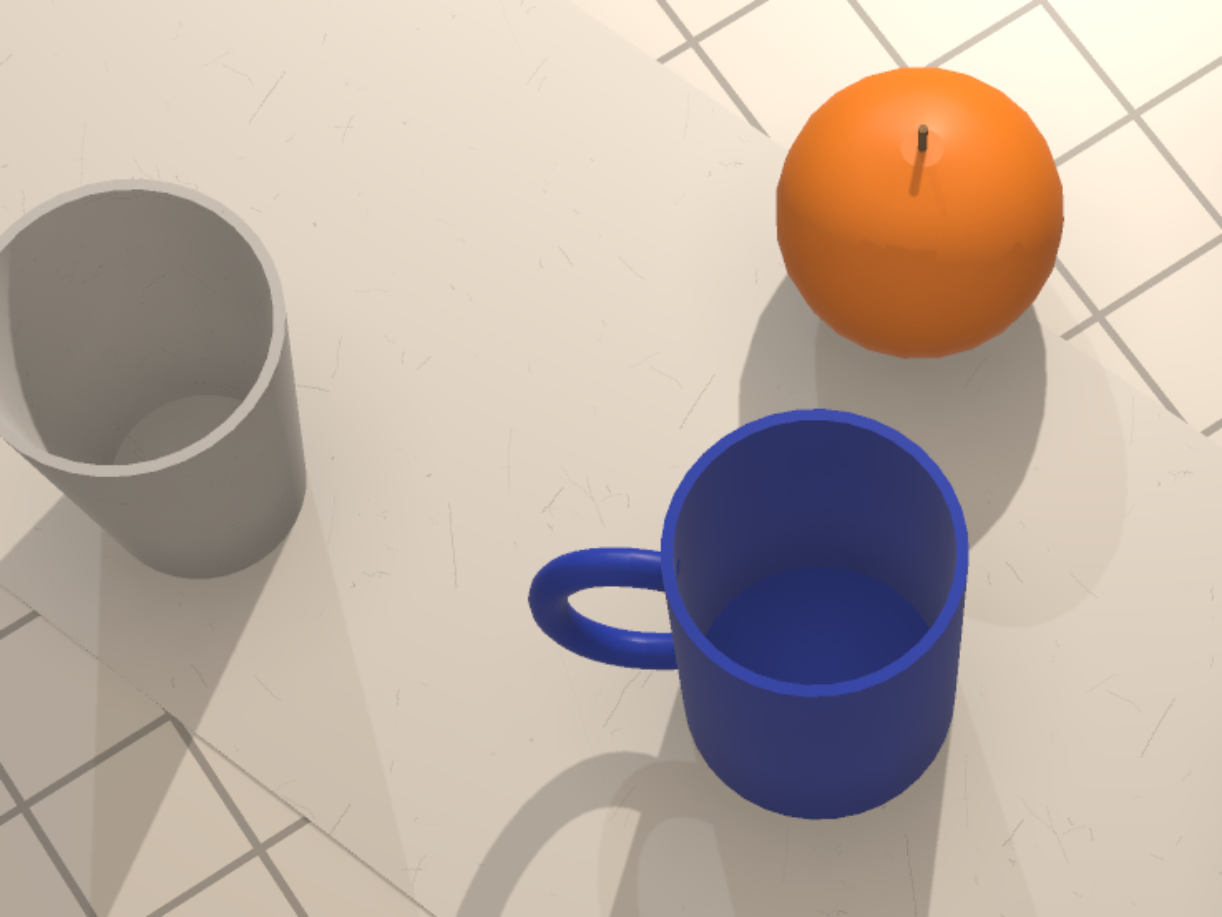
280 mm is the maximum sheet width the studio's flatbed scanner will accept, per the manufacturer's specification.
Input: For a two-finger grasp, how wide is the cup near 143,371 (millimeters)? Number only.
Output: 109
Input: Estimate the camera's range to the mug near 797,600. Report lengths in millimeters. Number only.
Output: 839
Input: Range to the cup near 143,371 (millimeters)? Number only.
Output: 839
